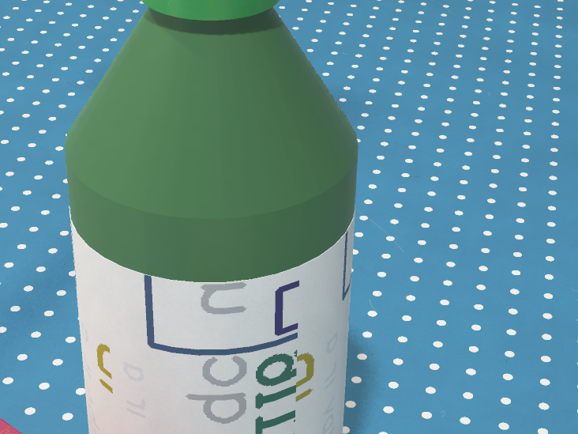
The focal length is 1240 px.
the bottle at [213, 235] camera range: 254 millimetres
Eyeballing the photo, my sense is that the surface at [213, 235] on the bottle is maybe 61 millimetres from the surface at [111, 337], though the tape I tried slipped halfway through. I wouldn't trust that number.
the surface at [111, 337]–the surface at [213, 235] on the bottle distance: 41 millimetres
